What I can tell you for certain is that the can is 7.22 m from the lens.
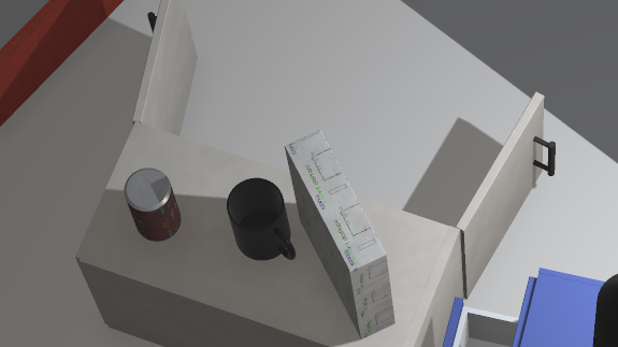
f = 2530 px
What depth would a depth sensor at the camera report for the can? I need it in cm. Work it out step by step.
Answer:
Distance ≈ 722.0 cm (your figure)
Answer: 722.0 cm
